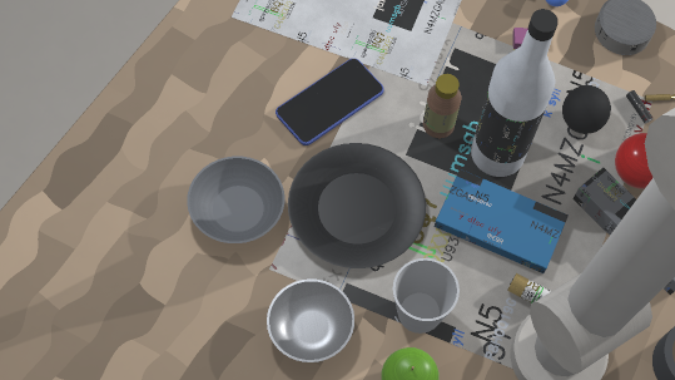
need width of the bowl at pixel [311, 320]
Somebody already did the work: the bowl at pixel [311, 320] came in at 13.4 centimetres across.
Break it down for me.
True size ~ 13.4 cm (your figure)
No estimate is needed, so the answer is 13.4 cm.
